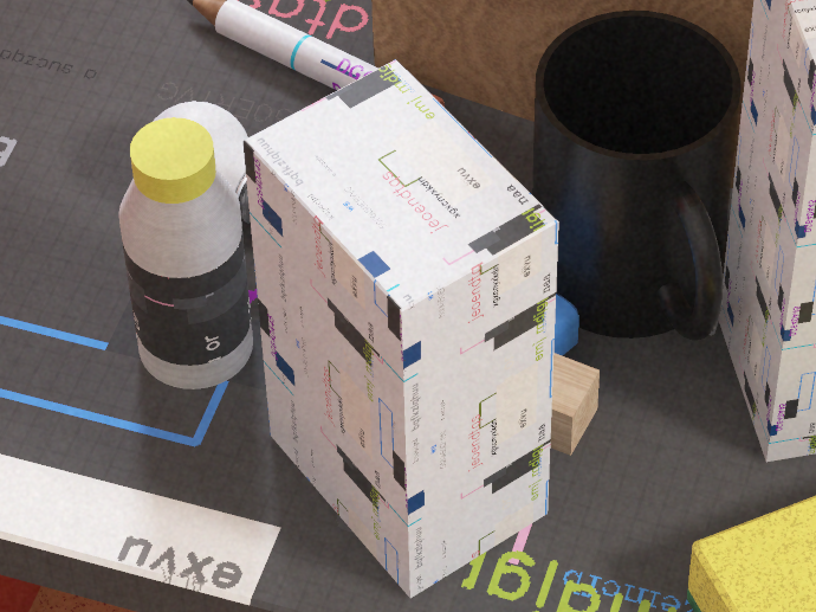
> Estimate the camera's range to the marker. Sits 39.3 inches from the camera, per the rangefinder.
39.3 inches
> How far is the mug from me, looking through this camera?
34.3 inches
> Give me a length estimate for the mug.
4.3 inches
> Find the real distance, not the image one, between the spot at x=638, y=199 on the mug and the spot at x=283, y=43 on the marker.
7.2 inches
